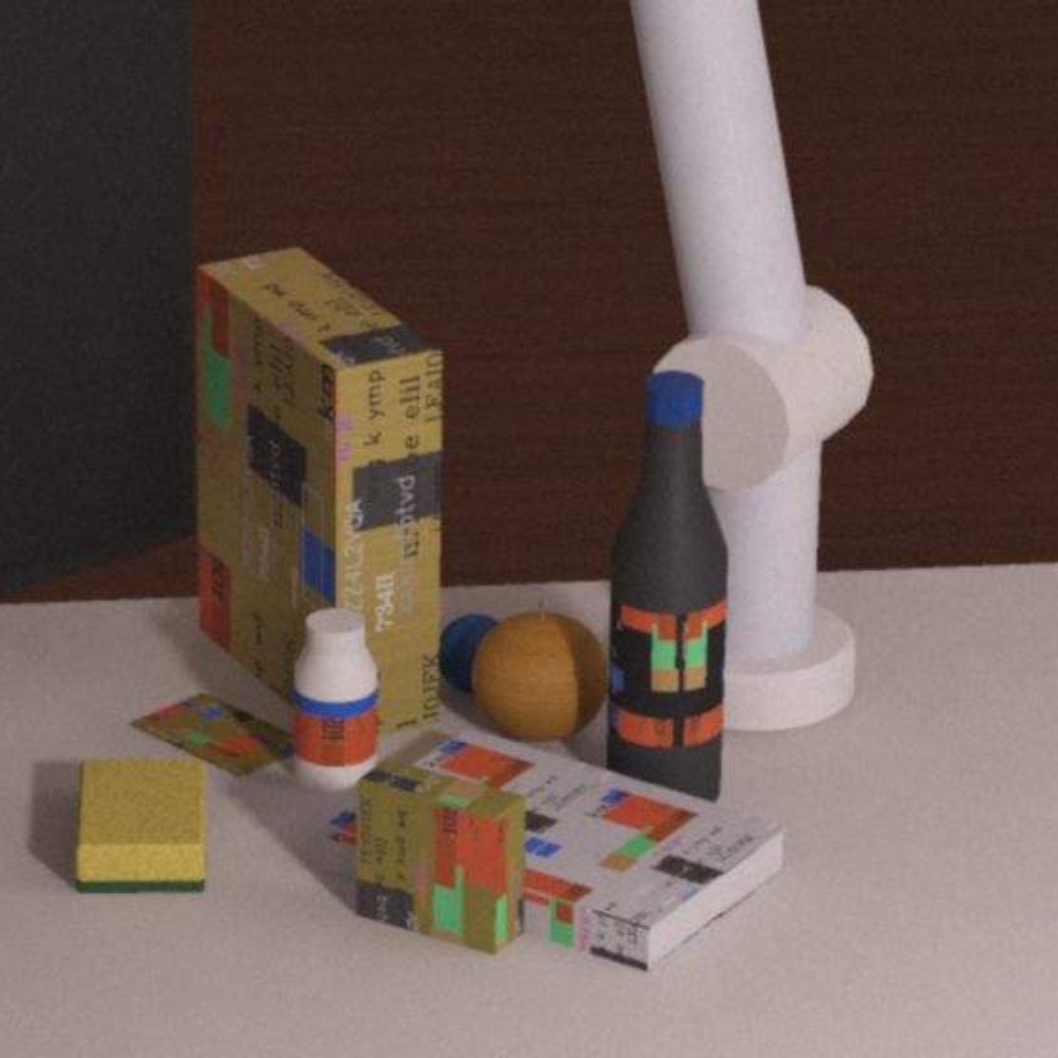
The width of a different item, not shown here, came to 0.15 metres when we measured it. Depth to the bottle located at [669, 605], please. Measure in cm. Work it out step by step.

True size ≈ 5.9 cm
Edges: (610, 584), (725, 587)
Apparent size = √((725 − 610)² + (587 − 584)²) = 115 px
Focal length ≈ 6390 px
Depth = focal length × true size ÷ apparent size = 6390 × 5.9 ÷ 115 = 327.8 cm
